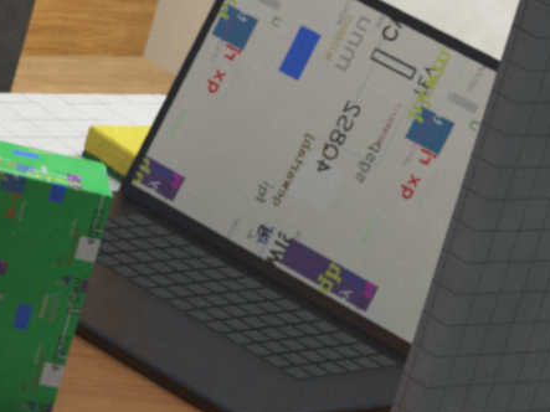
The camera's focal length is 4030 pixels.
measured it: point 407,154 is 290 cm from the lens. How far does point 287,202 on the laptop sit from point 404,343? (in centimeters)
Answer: 15 cm
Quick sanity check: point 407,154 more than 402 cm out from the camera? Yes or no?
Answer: no
